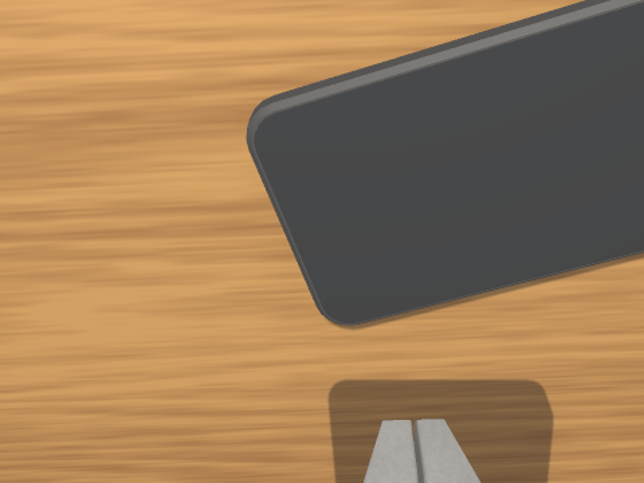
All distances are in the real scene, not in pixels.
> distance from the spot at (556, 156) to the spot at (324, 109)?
5.8 cm
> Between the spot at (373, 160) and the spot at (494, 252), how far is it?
4.2 cm
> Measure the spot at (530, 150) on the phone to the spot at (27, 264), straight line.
13.9 cm
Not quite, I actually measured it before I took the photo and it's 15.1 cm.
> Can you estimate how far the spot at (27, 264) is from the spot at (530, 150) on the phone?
15.1 cm
